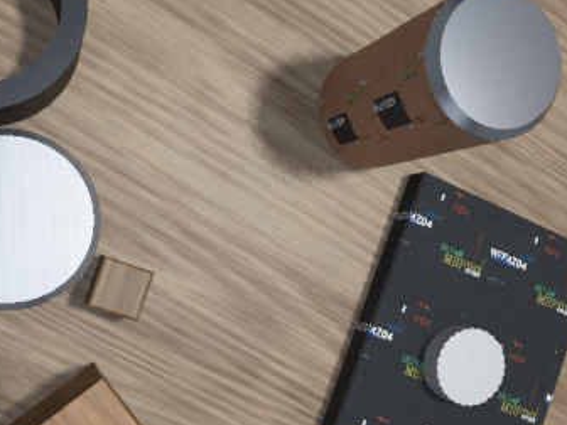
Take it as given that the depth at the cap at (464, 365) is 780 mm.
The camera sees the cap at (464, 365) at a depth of 780 mm.
